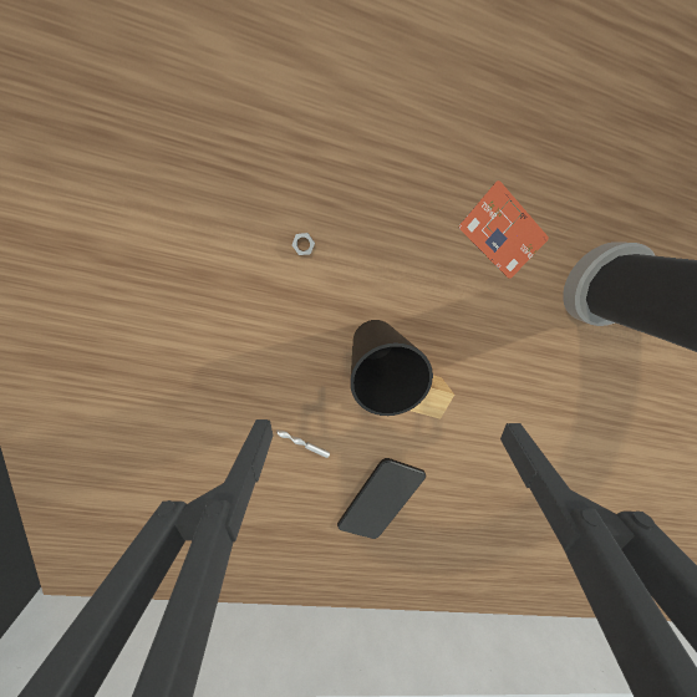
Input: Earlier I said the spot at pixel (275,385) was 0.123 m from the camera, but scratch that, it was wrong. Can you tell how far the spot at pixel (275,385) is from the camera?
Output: 0.345 m
